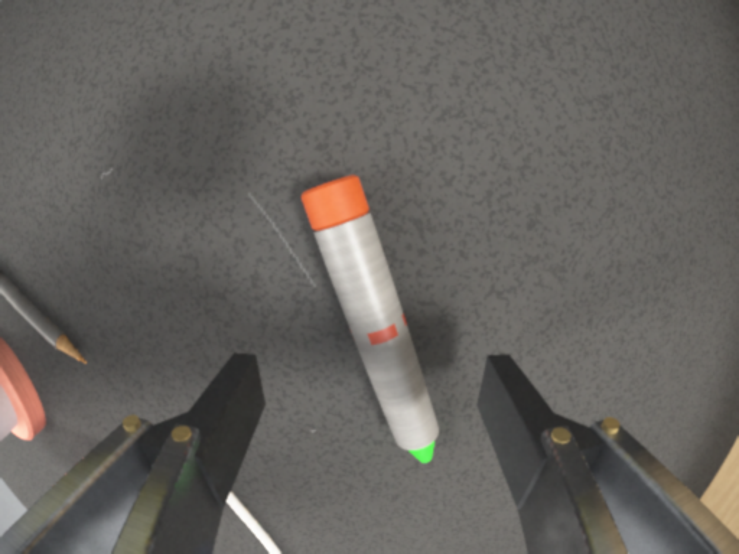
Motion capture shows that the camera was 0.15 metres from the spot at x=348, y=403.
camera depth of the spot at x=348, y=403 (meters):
0.15
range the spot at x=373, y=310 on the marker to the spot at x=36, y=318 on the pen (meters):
0.215
